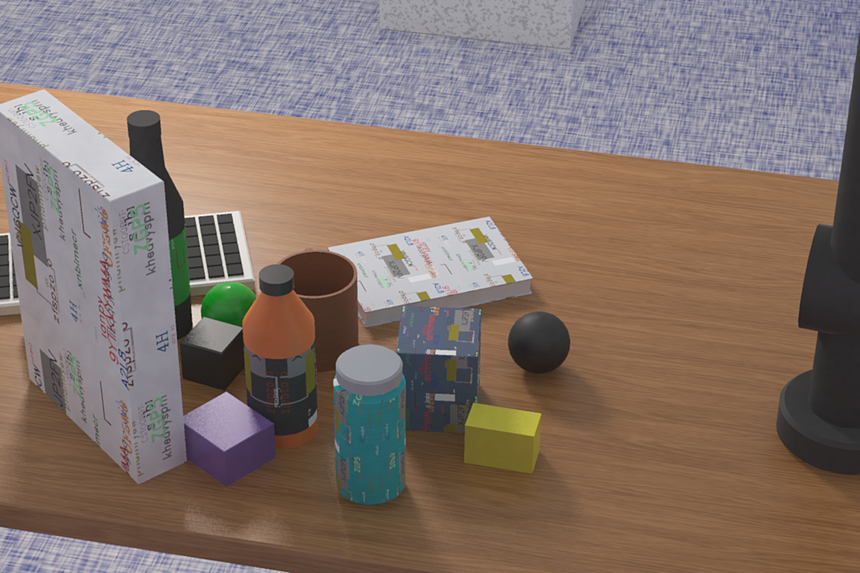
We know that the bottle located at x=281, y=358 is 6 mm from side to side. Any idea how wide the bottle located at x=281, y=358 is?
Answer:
It looks closer to 6 cm, so I'd double-check that 6 mm.
